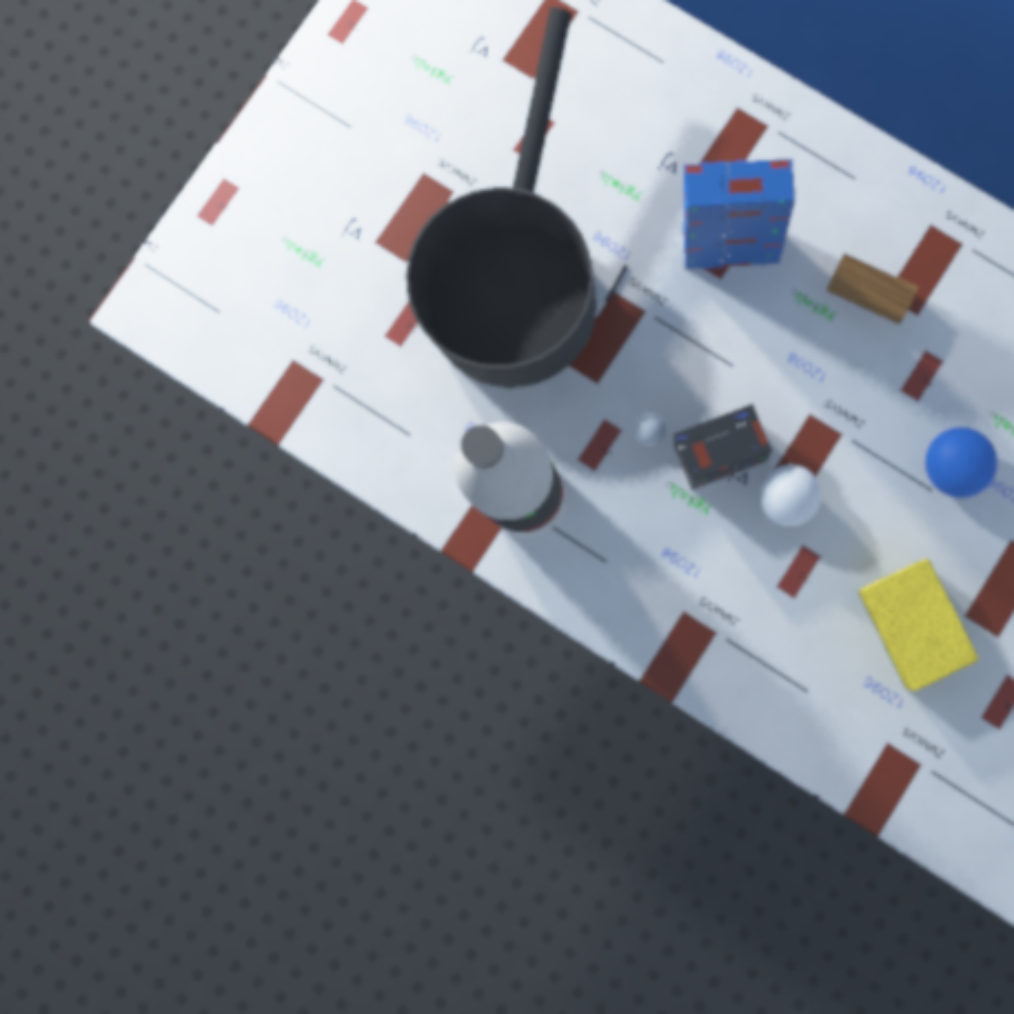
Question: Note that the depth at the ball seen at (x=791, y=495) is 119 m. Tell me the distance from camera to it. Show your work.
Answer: 119 m can't be right, so I'll go by the picture.
True span ≈ 5.3 cm
Opposite edges: (762, 495), (819, 495)
Span in the image = 819 - 762 = 57 px
Focal length ≈ 1300 px
Distance = focal length × true span / span in the image = 1300 × 5.3 / 57 = 120.9 cm
